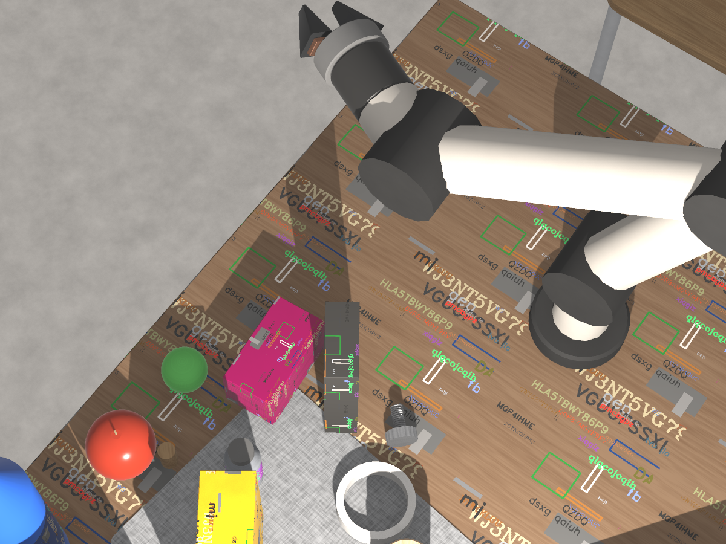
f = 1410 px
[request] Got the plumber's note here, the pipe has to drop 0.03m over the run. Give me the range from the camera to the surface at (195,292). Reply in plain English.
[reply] Roughly 1.81m.
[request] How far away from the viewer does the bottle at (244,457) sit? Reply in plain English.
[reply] 1.61m.
